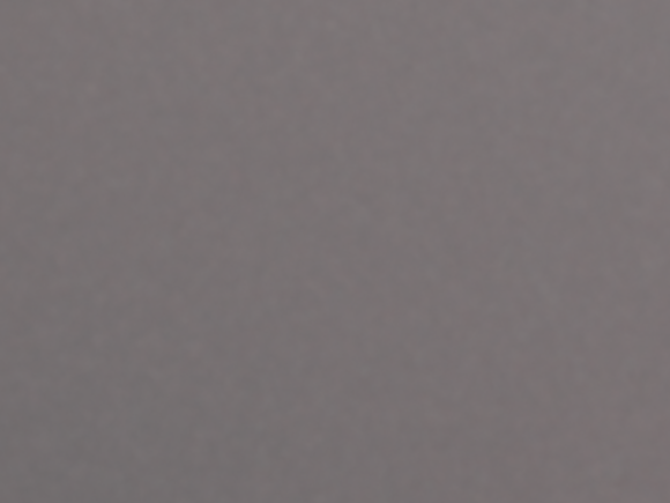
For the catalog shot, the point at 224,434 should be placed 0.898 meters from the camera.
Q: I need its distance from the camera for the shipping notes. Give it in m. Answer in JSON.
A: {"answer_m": 0.544}
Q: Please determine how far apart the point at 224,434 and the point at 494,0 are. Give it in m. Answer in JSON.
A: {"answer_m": 0.073}
